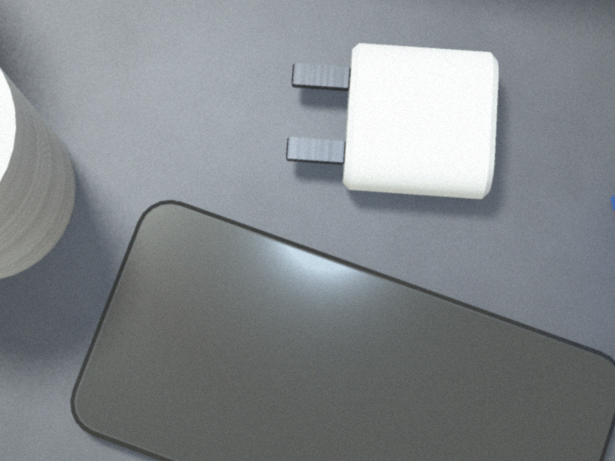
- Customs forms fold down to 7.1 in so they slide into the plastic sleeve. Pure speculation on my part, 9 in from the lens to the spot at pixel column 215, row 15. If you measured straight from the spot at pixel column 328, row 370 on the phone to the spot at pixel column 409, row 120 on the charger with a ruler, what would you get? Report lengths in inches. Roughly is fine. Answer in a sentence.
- From the spot at pixel column 328, row 370 on the phone to the spot at pixel column 409, row 120 on the charger it is 3 in.
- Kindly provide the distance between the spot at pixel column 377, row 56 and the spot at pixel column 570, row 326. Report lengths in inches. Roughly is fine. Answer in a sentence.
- The spot at pixel column 377, row 56 and the spot at pixel column 570, row 326 are 4 in apart.
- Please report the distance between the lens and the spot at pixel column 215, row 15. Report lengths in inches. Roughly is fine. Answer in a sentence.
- The camera sees the spot at pixel column 215, row 15 at a depth of 14 in.
